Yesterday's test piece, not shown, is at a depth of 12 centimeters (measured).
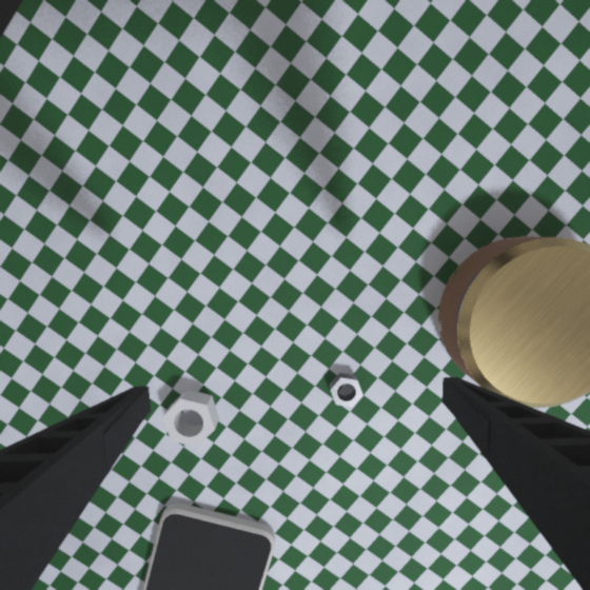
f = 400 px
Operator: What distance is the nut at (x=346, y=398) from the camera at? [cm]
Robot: 22.6 centimeters
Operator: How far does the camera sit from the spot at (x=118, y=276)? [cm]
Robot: 22.1 centimeters
